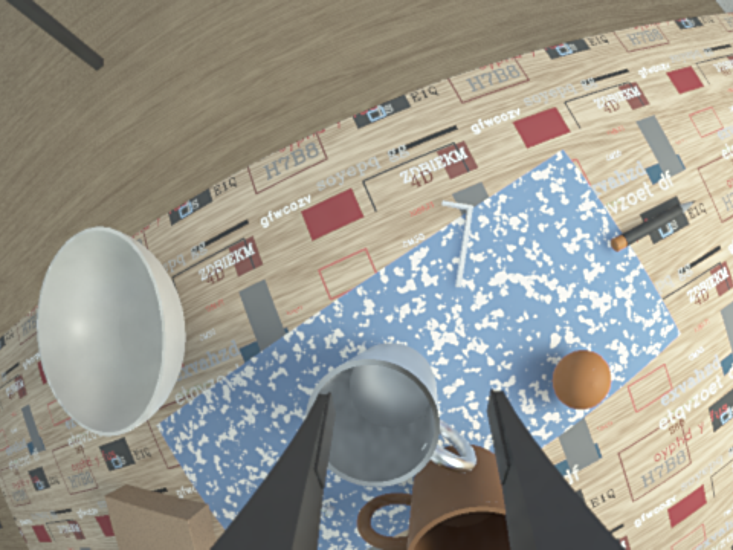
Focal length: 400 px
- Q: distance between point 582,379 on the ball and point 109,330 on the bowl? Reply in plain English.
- approx 43.5 cm
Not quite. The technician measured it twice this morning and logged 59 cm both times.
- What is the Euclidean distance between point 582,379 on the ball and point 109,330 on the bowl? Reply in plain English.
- From what you told me, 59 cm.
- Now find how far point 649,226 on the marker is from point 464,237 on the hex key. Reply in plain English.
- I get 22.6 cm.
